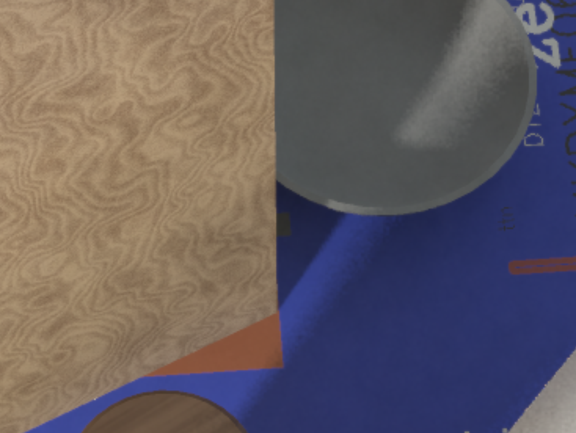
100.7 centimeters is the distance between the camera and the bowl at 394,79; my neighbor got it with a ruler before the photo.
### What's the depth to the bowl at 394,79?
100.7 centimeters

